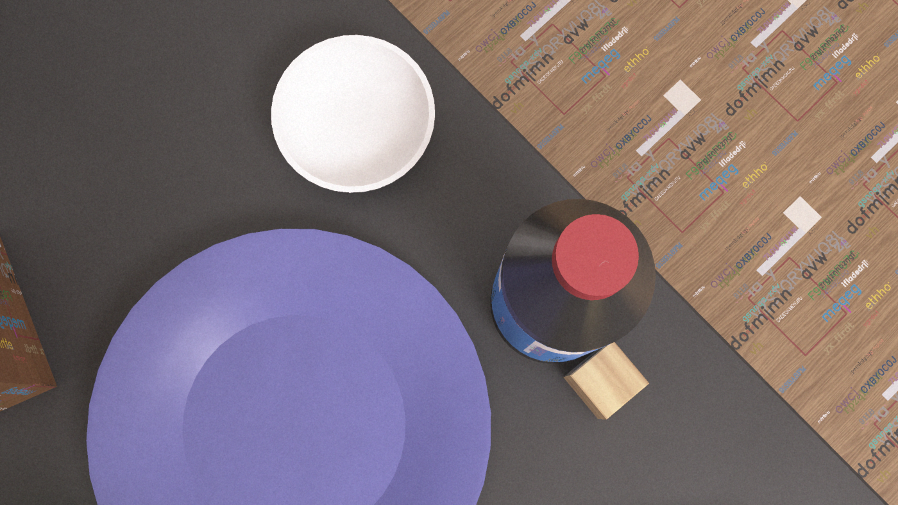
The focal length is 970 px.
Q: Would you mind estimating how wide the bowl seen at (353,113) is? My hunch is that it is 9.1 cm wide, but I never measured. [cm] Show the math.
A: Depth ≈ 48.9 cm
Edges: (271, 113), (434, 113)
Apparent span = 434 − 271 = 163 px
Real span = depth × apparent span / focal length = 48.9 × 163 / 970 = 8.2 cm
